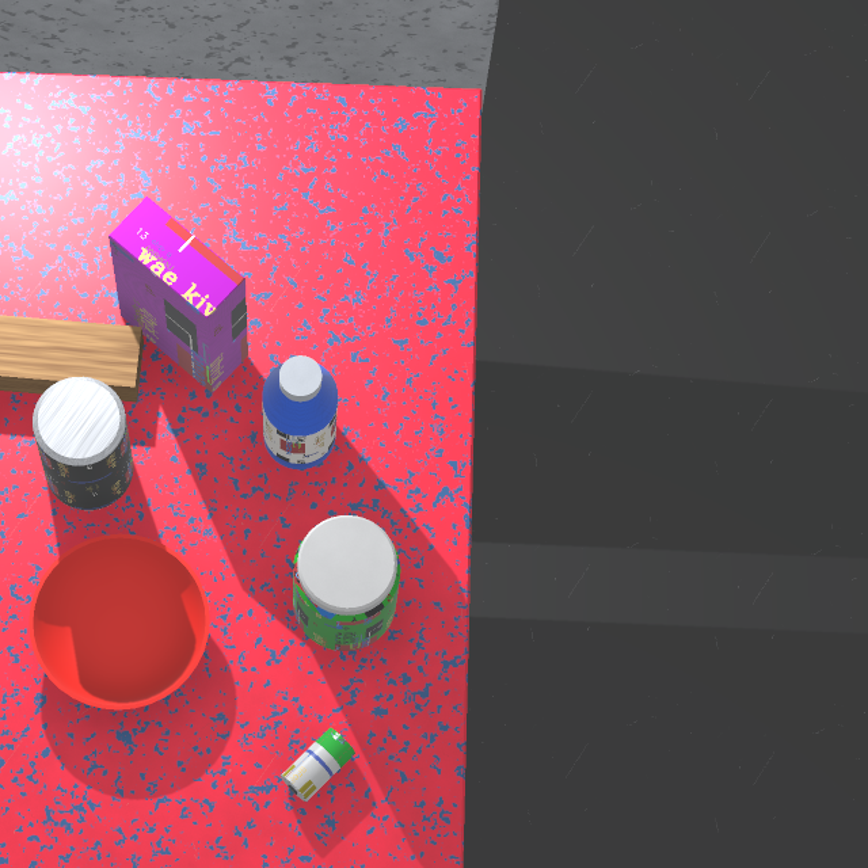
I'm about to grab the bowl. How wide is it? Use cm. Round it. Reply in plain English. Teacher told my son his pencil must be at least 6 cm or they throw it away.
Edge to edge, the bowl spans 13 cm.
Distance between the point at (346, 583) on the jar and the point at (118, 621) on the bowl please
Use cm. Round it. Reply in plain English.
A string stretched from the point at (346, 583) on the jar to the point at (118, 621) on the bowl would measure 20 cm.
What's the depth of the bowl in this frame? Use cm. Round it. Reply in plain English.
Measured from the camera, the bowl is 216 cm away.
